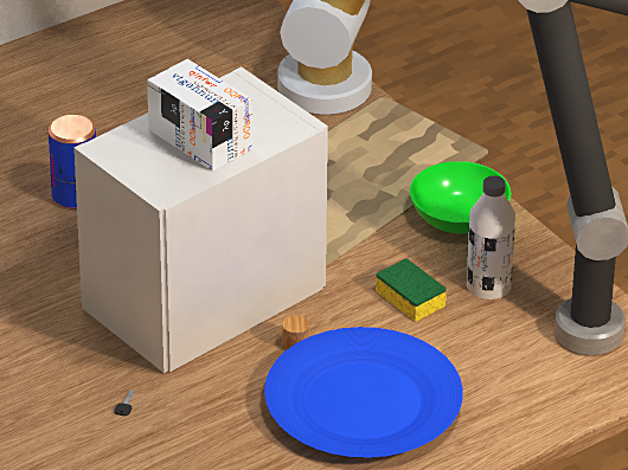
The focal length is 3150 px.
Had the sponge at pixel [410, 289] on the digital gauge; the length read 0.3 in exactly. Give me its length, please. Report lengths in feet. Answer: Roughly 0.3 ft. The 0.3 in figure must have the wrong number or unit.
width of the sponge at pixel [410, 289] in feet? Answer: 0.2 ft
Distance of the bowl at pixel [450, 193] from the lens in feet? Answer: 14.6 ft
